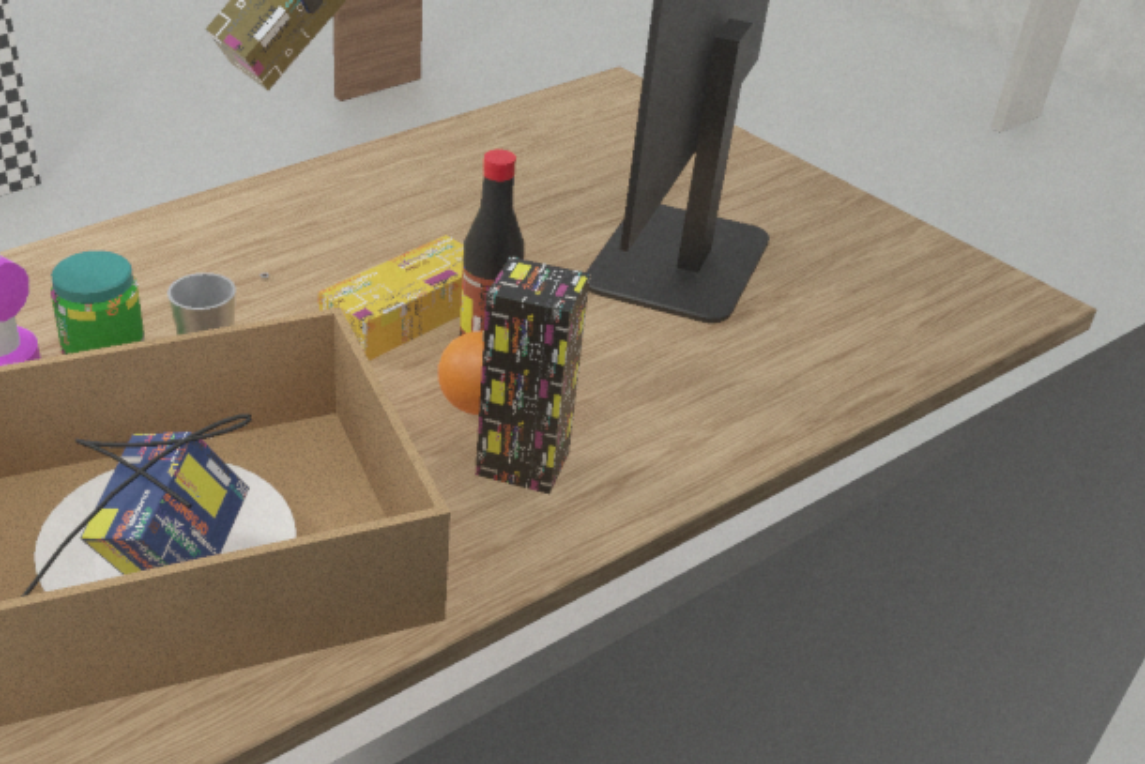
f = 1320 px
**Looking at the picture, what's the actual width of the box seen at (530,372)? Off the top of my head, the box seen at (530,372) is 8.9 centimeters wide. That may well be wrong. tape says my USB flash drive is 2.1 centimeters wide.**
roughly 8.2 centimeters

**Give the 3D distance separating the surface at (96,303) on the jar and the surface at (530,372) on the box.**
roughly 41.7 centimeters

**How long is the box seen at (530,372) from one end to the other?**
roughly 21 centimeters

